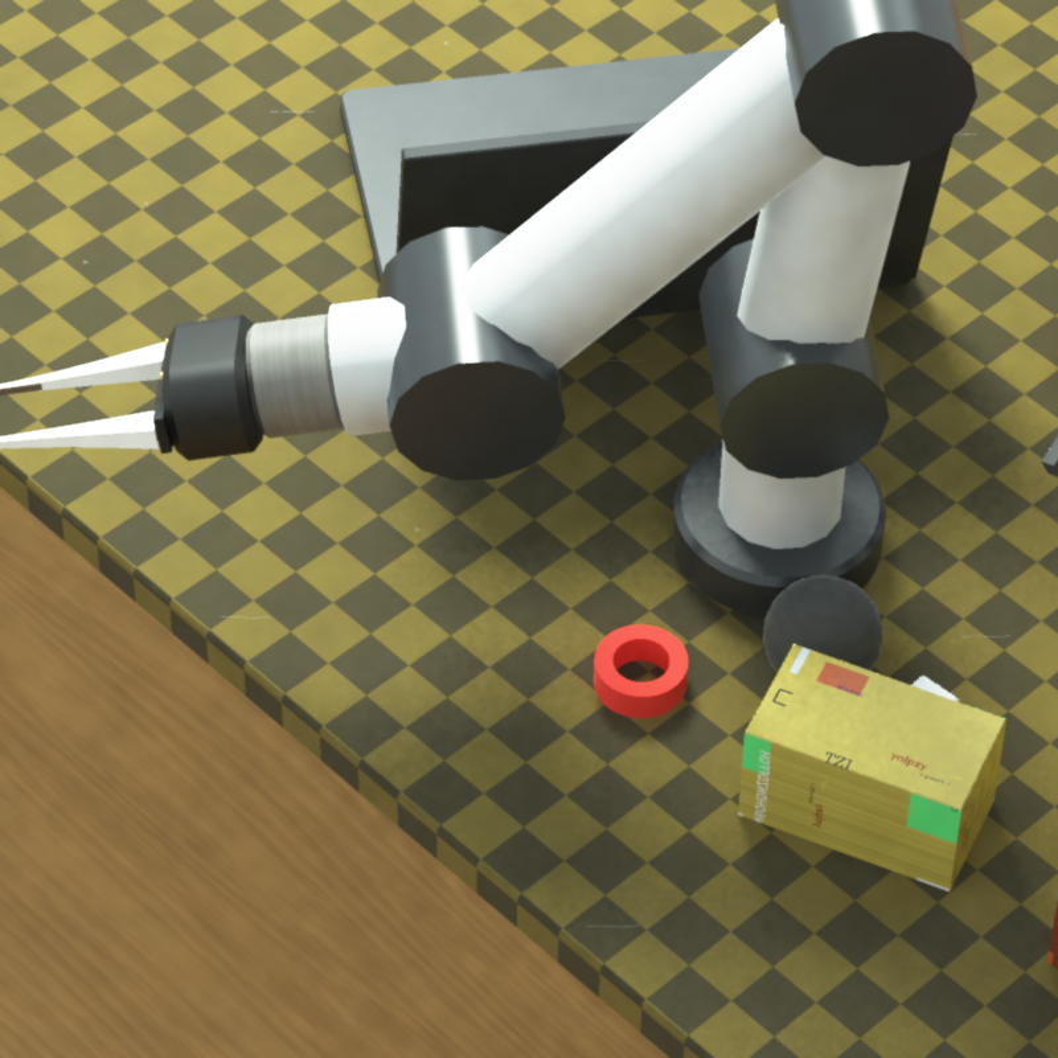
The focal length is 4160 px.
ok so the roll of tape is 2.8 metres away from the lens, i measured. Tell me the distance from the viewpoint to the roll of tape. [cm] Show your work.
Depth = 280.0 cm (from the question)
There's nothing to calculate: the depth is 280.0 cm.
